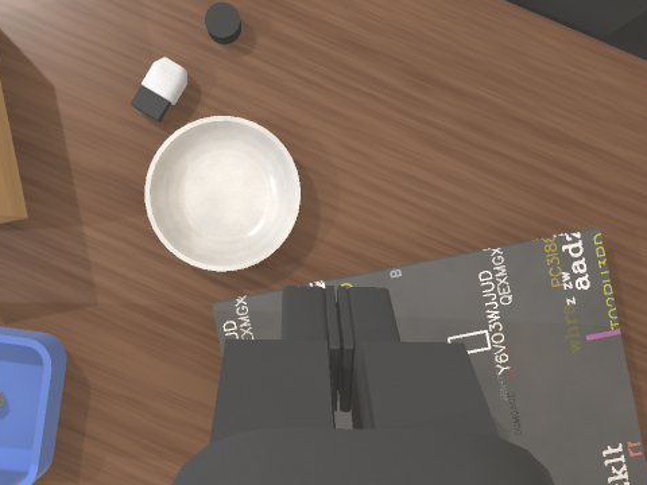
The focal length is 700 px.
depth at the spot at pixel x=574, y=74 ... 17.5in.
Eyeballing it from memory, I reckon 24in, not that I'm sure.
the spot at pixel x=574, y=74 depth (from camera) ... 17.5in.
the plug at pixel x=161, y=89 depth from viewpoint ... 16.3in.
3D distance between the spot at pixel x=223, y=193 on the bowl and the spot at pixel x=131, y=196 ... 2.3in.
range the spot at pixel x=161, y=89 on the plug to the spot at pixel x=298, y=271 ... 5.4in.
